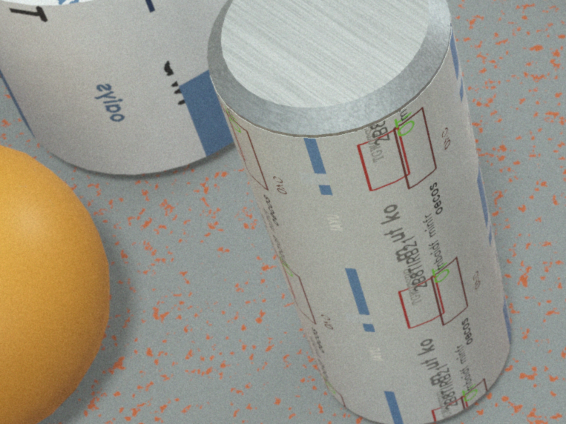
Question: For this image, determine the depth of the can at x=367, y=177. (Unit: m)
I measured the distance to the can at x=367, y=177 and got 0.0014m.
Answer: It looks closer to 0.397m, so I'd double-check that 0.0014m.

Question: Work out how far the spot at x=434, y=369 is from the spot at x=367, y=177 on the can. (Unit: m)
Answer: 0.083m.

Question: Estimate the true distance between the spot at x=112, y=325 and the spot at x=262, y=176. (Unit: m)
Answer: 0.133m.

